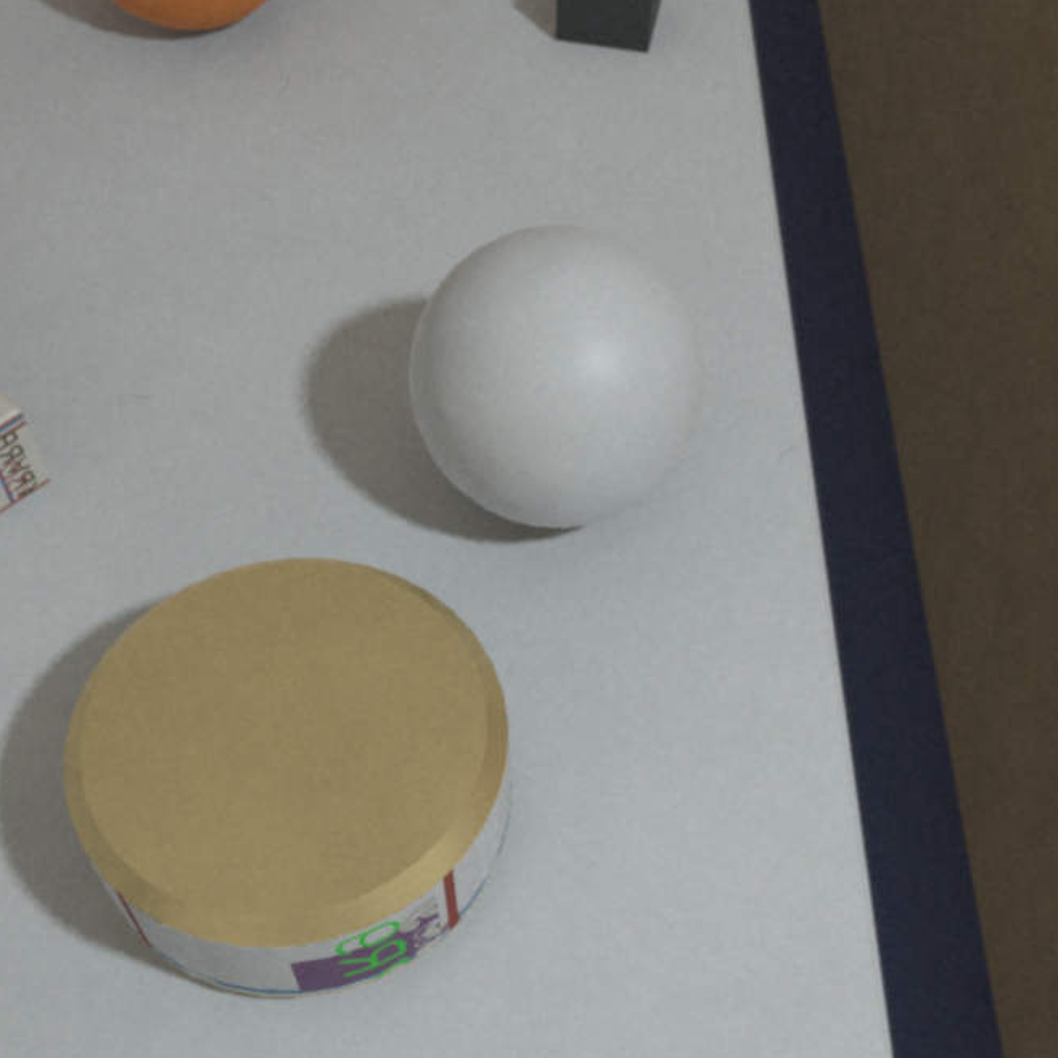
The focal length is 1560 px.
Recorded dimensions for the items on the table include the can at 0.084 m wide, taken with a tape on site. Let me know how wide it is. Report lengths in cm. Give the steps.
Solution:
Physical size ≈ 8.4 cm (as stated)
No estimate is needed, so the answer is 8.4 cm.
